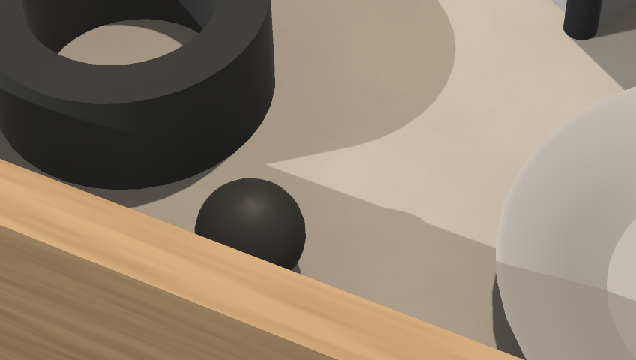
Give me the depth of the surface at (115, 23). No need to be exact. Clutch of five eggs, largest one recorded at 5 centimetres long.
65 centimetres

